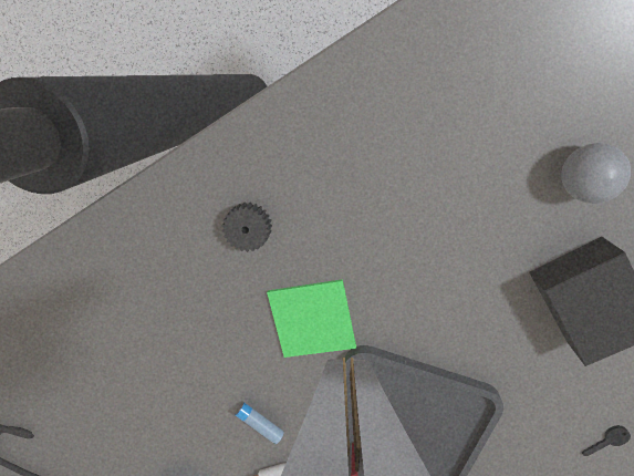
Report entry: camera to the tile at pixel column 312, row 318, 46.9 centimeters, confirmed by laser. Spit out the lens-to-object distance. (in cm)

46.9 centimeters

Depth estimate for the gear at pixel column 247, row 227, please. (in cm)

Approx. 44.6 centimeters

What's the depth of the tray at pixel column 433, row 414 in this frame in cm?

Approx. 49.6 centimeters

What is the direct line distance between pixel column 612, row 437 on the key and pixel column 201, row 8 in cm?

Approx. 118.4 centimeters

